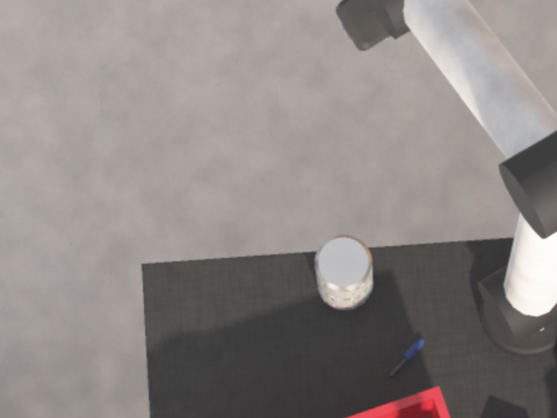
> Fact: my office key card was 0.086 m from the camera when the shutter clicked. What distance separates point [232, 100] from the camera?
Approx. 4.03 m
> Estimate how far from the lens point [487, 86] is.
Approx. 2.56 m
